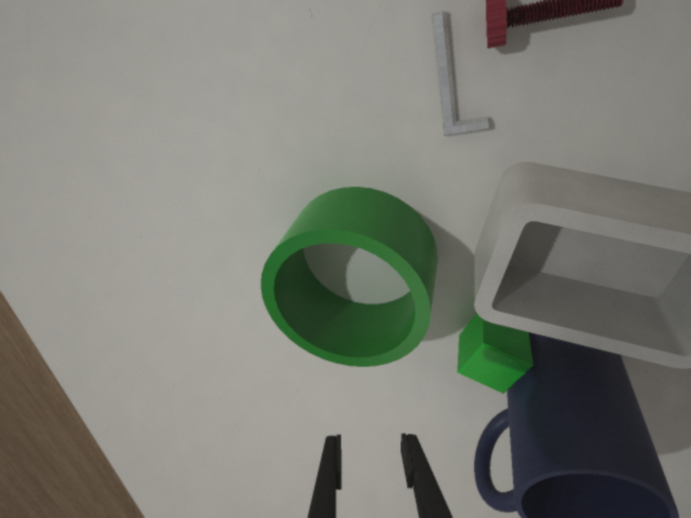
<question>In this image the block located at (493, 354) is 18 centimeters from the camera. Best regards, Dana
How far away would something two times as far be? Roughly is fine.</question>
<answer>36 centimeters.</answer>
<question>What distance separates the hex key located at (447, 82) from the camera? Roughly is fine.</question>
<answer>Roughly 15 centimeters.</answer>
